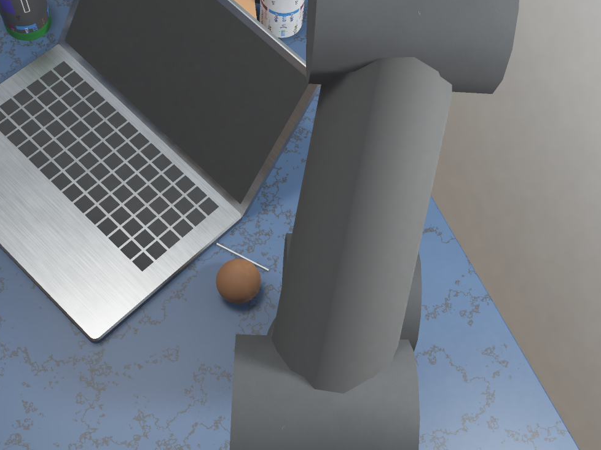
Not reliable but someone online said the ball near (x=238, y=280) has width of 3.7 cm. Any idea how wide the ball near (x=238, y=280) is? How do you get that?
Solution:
Depth ≈ 95.8 cm
Edge pixels: (222, 296), (254, 265)
Apparent size = √((254 − 222)² + (296 − 265)²) = 45 px
Focal length ≈ 920 px
True size = depth × apparent size ÷ focal length = 95.8 × 45 ÷ 920 = 4.7 cm
